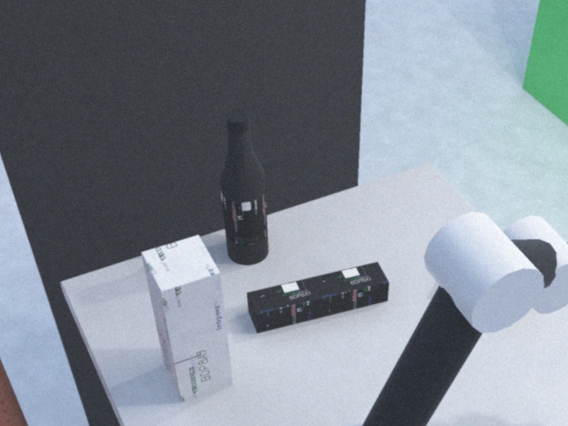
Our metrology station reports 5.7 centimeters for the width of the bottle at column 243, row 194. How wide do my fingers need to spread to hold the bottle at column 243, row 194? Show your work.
Physical span = 5.7 cm (your figure)
So the width is 5.7 cm.
